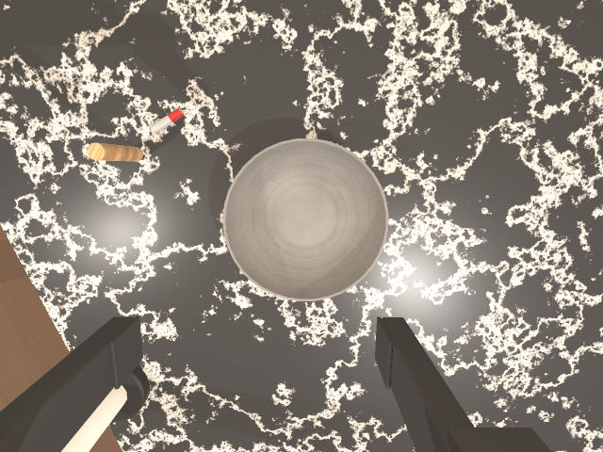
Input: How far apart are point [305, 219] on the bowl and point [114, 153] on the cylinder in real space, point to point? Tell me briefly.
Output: Straight-line distance, point [305, 219] on the bowl to point [114, 153] on the cylinder: 23.4 cm.
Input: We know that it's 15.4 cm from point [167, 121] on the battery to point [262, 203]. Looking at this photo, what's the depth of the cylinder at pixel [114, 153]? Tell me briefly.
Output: The cylinder at pixel [114, 153] sits 36.4 cm from the camera.
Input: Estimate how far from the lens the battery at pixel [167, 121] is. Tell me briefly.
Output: The distance from the camera to the battery at pixel [167, 121] is 41.2 cm.
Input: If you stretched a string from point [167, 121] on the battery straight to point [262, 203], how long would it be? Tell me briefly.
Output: A straight line from point [167, 121] on the battery to point [262, 203] would be 15.4 cm long.
